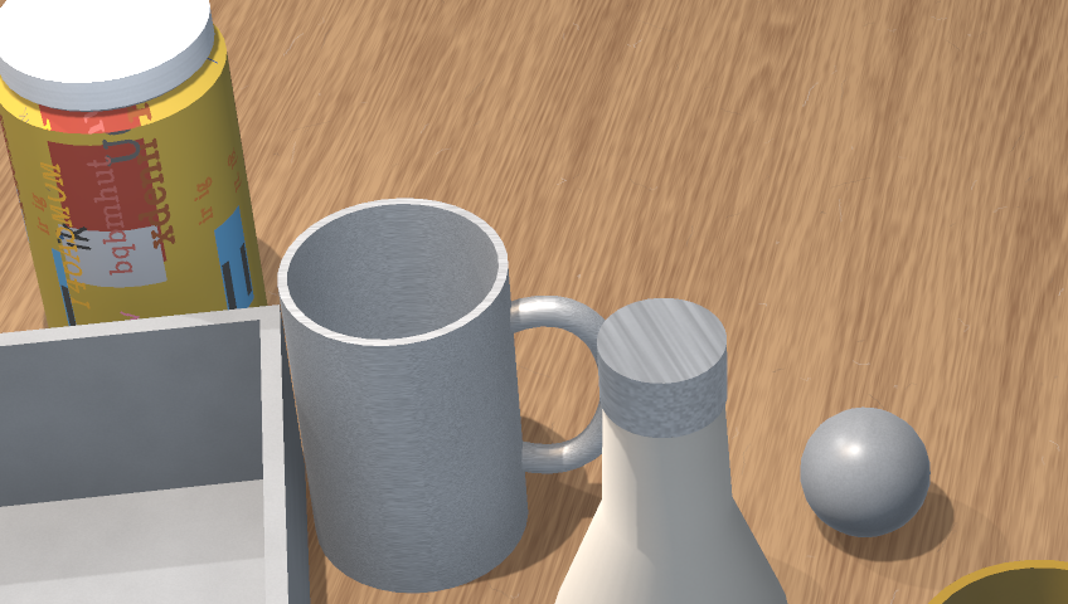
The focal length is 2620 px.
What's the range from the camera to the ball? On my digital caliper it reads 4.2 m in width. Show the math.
4.2 m can't be right, so I'll go by the picture.
True size ≈ 4.2 cm
Endpoints: (801, 472), (930, 472)
Size in the image = 930 - 801 = 129 px
Distance from the camera = focal length * true size / size in the image = 2620 * 4.2 / 129 = 85.3 cm
